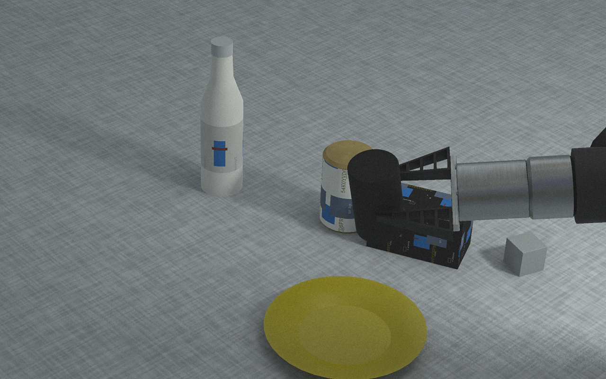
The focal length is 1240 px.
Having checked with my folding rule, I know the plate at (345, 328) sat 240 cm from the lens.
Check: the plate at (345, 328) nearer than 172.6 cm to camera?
no
